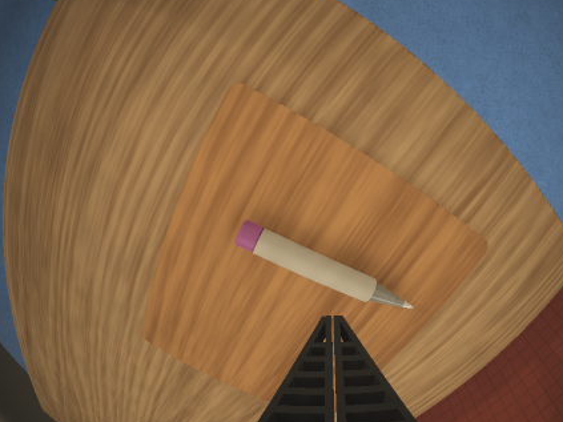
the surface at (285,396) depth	90 mm.
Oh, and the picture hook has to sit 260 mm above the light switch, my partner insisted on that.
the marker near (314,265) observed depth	180 mm.
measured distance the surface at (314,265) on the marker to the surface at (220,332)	120 mm.
